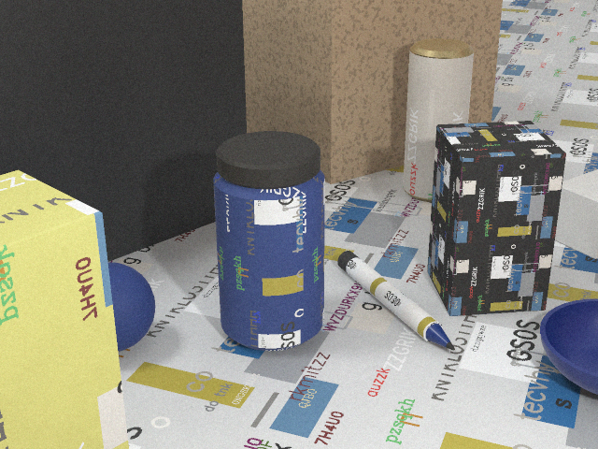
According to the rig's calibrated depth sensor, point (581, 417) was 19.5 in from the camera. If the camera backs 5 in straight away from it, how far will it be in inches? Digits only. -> 24.5
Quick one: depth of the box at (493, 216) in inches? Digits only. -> 22.2
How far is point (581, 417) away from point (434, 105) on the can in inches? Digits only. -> 12.4
